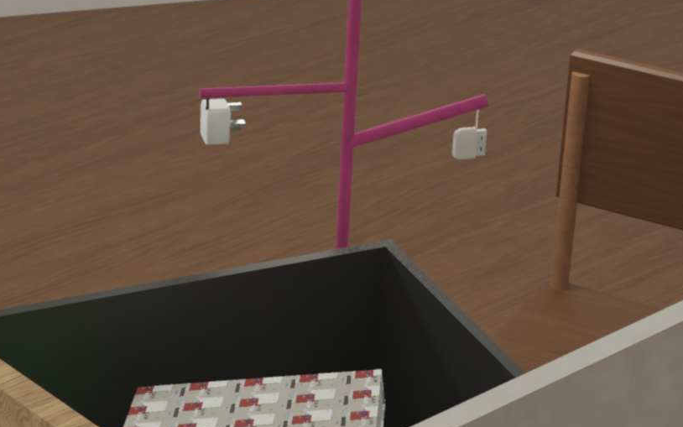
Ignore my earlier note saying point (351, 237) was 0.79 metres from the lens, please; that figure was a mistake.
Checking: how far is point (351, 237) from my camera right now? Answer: 4.8 metres.
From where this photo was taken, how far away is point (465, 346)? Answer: 2.23 metres.
